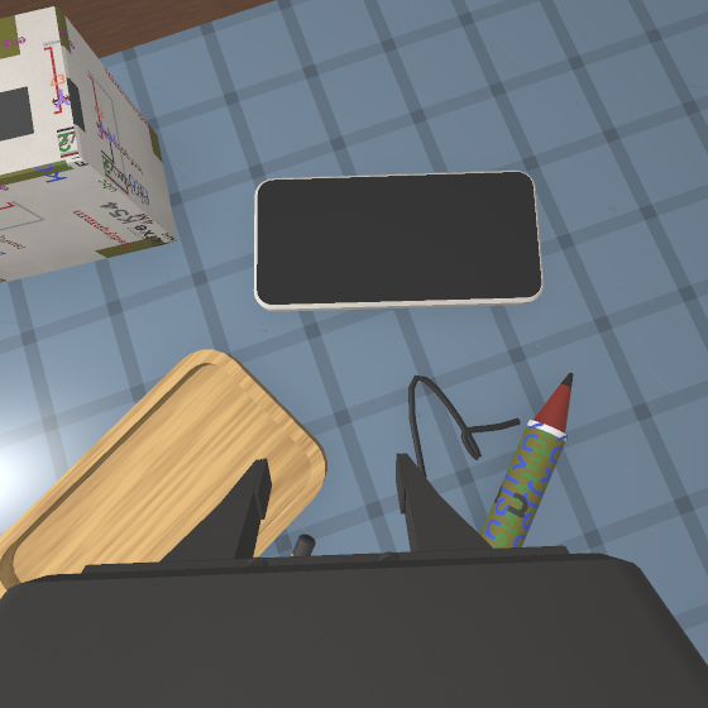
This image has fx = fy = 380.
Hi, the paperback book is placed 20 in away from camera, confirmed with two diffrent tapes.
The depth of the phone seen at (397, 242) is 7.6 in.
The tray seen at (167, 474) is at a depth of 7.3 in.
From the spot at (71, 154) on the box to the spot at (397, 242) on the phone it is 5.4 in.
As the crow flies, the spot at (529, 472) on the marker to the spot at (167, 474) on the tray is 6.8 in.
